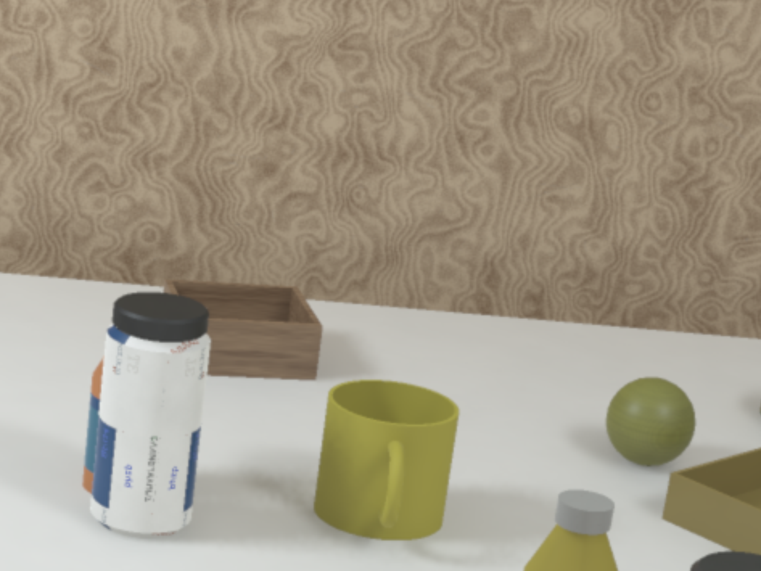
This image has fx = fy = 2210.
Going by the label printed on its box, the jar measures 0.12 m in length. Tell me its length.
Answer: 0.12 m.
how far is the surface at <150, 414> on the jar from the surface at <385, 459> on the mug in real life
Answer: 0.13 m.
